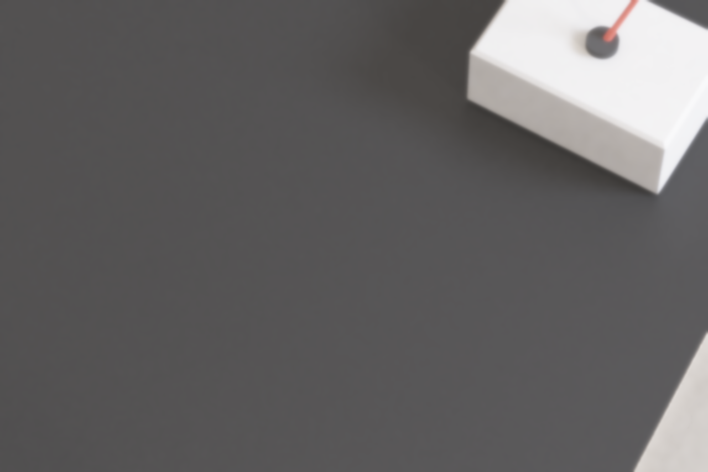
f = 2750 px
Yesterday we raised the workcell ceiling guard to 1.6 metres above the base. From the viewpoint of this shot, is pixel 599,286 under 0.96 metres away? Nope.
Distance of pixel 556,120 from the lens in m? About 1.3 metres.
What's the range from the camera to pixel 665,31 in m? About 1.3 metres.
